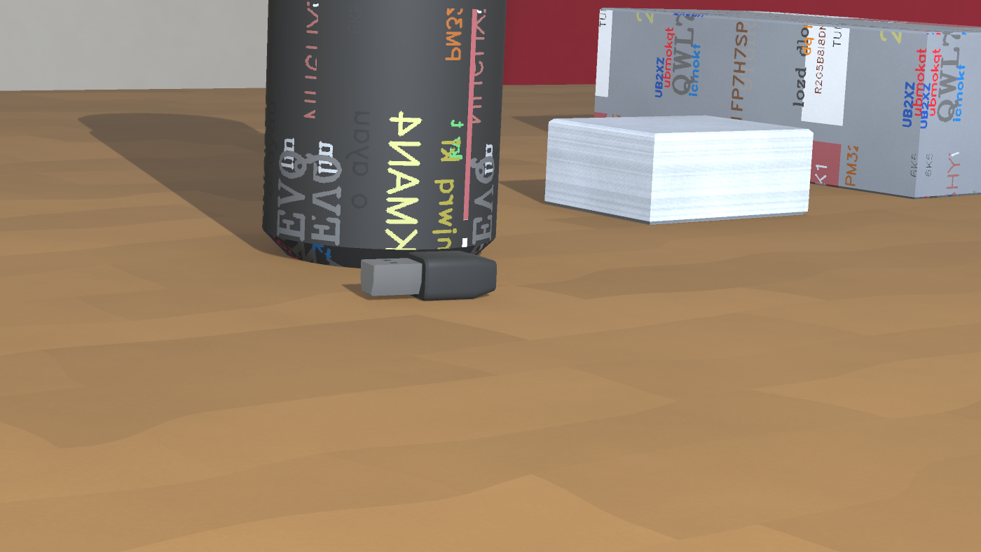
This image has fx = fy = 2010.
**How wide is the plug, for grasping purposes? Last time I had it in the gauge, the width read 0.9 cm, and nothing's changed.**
Using the given value, 0.9 cm.

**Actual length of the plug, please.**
It's 2.6 cm long.

